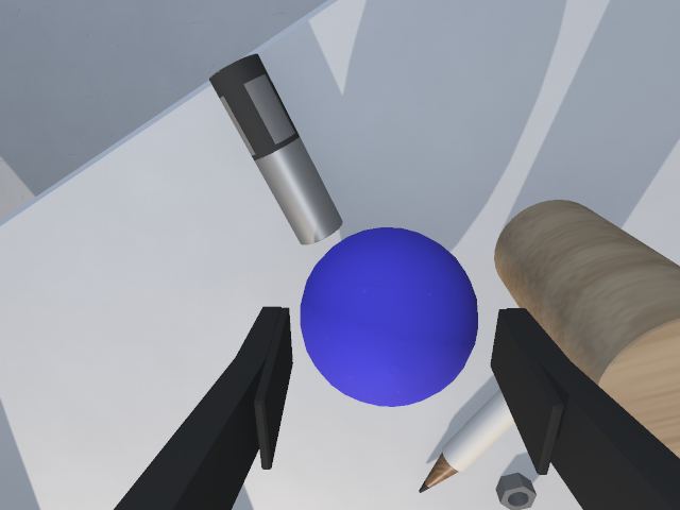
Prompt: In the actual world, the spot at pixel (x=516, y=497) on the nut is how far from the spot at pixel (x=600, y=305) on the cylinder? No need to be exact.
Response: Going straight from the spot at pixel (x=516, y=497) on the nut to the spot at pixel (x=600, y=305) on the cylinder covers 17 cm.

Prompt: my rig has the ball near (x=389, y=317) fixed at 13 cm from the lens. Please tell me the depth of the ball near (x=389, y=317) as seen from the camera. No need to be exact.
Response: Relative to the camera, the ball near (x=389, y=317) sits at a depth of 13 cm.

